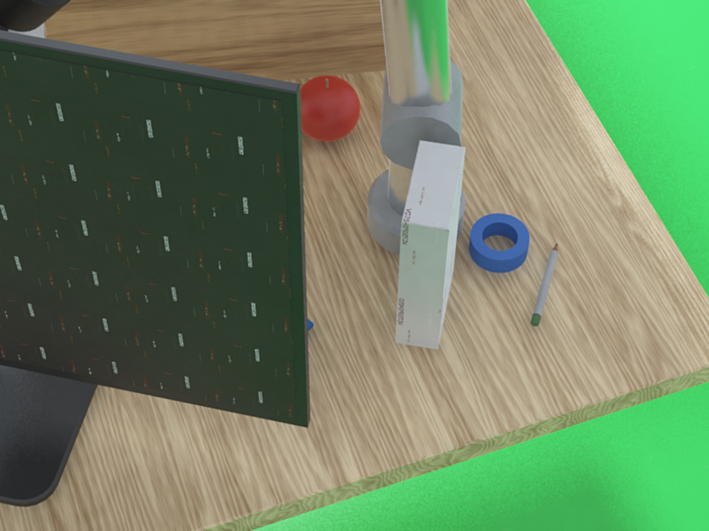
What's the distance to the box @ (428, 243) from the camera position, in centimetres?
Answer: 120 cm
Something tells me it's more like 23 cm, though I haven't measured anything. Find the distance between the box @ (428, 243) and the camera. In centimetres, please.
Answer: 120 cm
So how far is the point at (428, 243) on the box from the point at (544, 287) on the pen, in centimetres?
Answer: 18.5 cm
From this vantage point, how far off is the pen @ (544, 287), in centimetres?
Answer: 134.6 cm
